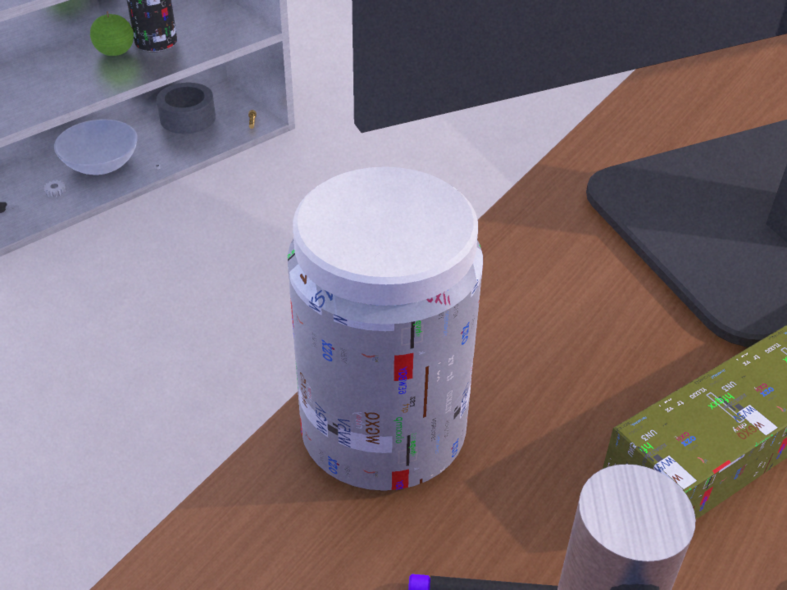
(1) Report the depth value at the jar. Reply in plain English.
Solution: Close to 38.1 cm.
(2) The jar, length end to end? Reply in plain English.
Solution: That's around 14.9 cm.
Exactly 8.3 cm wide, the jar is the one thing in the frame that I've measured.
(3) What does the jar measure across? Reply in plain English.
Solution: 8.3 cm wide.
